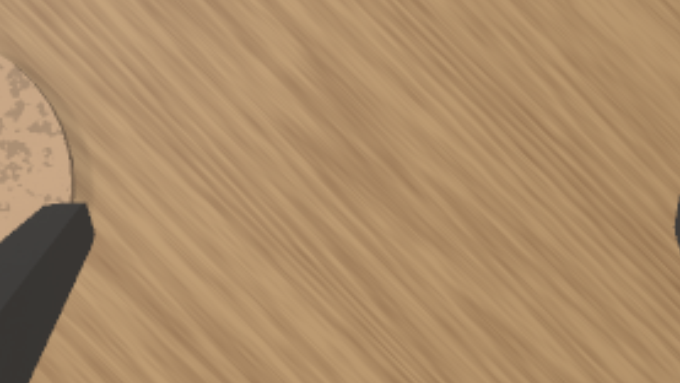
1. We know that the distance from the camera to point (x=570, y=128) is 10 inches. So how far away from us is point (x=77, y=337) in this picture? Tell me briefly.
It's 9.6 inches away.
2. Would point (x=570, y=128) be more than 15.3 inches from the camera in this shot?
No.
